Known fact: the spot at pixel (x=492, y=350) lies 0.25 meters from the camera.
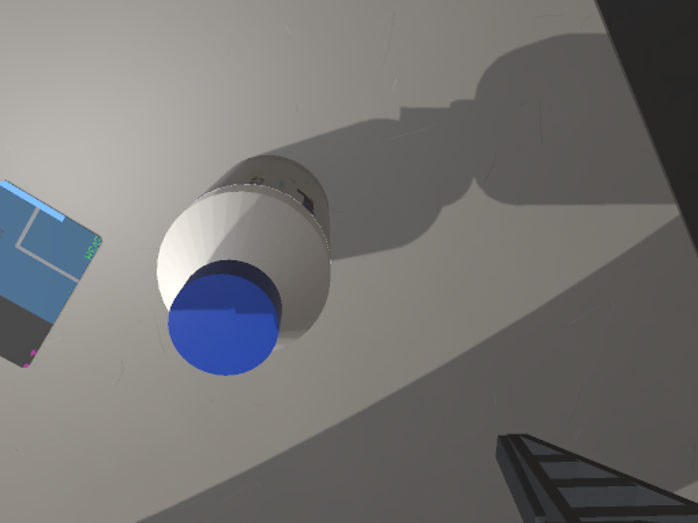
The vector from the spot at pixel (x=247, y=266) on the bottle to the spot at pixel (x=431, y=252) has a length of 0.119 meters.
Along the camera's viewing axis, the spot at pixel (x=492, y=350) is 0.25 meters out.
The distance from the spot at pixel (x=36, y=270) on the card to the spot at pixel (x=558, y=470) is 0.216 meters.
